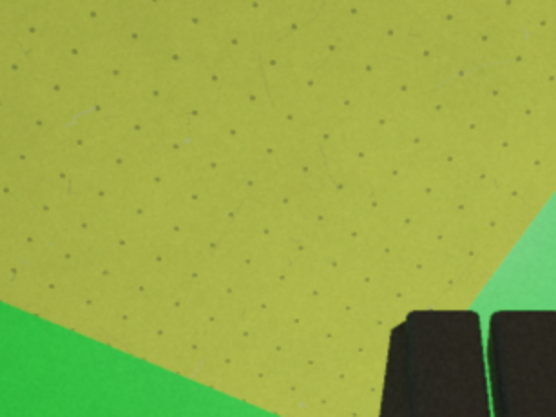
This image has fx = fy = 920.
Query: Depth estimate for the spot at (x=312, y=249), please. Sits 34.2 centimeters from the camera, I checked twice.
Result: 34.2 centimeters
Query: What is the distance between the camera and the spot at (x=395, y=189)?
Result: around 33 centimeters
